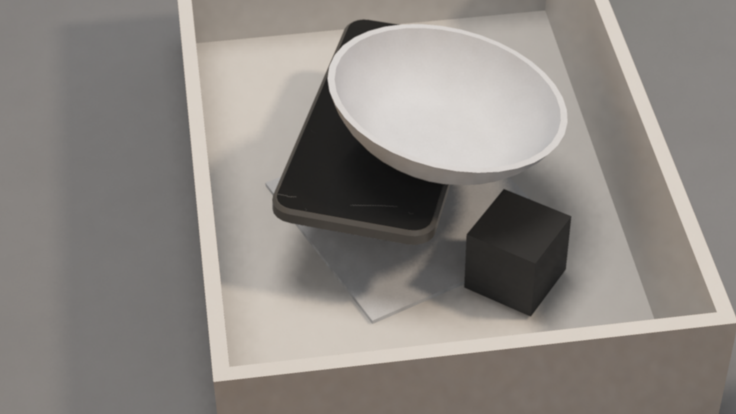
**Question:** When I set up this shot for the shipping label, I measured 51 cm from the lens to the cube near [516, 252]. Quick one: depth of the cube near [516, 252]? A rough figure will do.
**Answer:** 51 cm.

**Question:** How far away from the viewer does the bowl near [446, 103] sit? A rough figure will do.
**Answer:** 55 cm.

